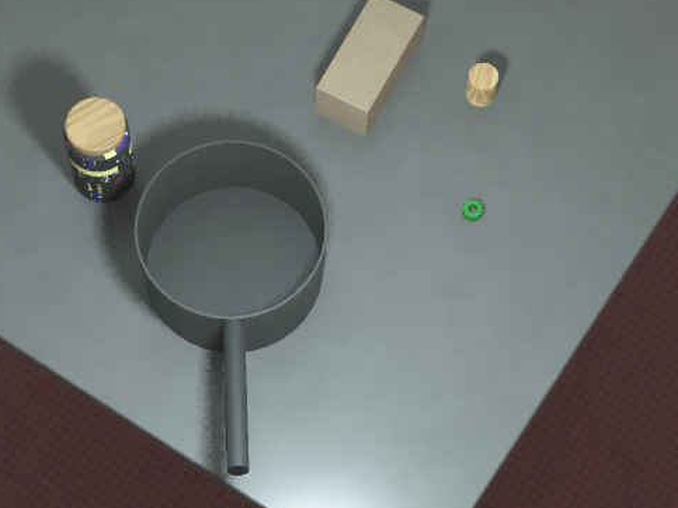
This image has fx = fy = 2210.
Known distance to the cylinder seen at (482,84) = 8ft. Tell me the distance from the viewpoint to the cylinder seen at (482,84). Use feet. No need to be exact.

8ft

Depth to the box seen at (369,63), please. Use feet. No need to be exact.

8ft

